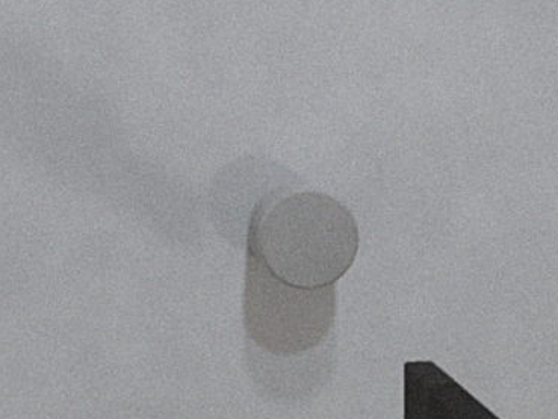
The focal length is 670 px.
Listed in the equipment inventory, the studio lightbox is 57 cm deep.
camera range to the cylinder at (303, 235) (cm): 22
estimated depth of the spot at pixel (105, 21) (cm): 23
